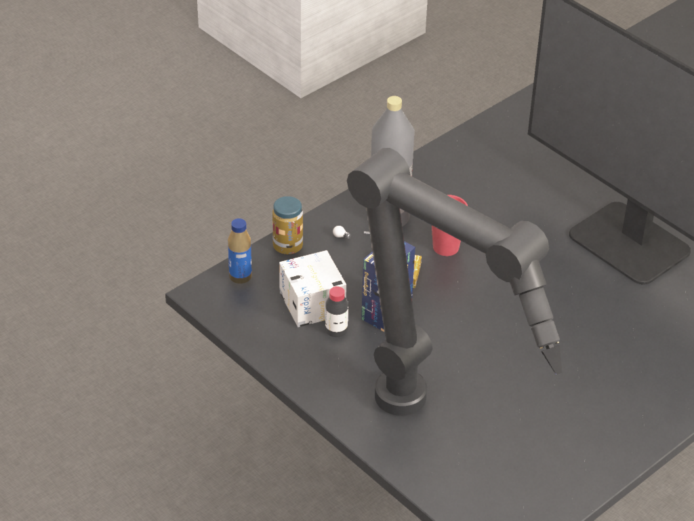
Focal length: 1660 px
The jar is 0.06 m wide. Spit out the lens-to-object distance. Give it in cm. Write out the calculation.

Actual span ≈ 6.0 cm (as stated)
Edges: (272, 225), (302, 225)
Span in the image = 302 - 272 = 30 px
Depth = focal length × actual span / span in the image = 1660 × 6.0 / 30 = 332.0 cm
